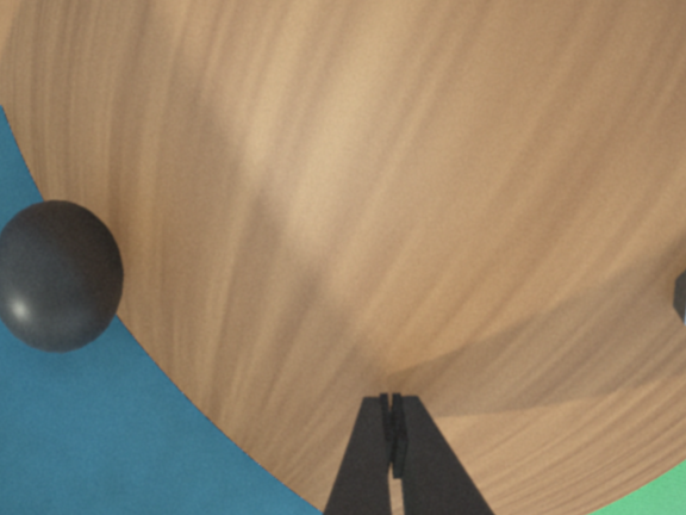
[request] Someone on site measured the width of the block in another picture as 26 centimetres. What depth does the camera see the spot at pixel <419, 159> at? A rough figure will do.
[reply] Around 6 centimetres
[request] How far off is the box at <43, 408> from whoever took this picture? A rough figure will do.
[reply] Around 7 centimetres
